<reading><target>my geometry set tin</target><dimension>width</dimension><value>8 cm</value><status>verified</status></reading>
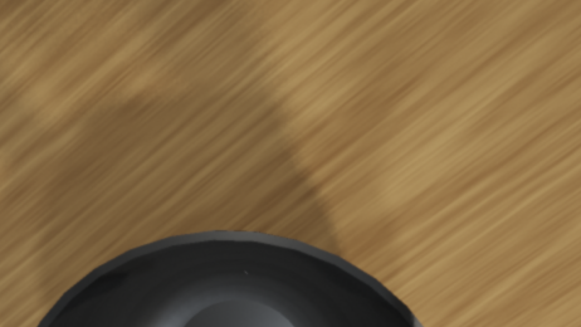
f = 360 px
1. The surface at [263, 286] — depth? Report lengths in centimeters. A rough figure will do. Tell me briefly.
Depth: 16 cm.
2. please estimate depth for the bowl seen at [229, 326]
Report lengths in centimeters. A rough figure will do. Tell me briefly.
The depth is 16 cm.
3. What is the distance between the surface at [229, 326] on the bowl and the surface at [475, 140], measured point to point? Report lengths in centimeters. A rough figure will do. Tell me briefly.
About 14 cm apart.
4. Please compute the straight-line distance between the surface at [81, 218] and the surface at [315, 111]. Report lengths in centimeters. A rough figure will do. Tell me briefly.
About 11 cm apart.
